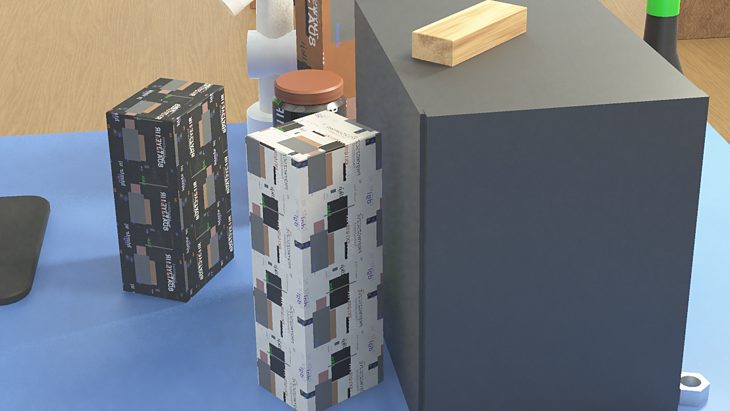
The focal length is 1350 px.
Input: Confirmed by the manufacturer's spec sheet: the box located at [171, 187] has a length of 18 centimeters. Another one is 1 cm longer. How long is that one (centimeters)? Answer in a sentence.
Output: That would be 19 cm.
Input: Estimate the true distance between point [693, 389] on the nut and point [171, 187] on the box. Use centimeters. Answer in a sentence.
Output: I get 41.6 cm.
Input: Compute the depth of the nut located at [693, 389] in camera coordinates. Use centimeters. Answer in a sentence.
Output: The camera is 93.8 cm from the nut located at [693, 389].
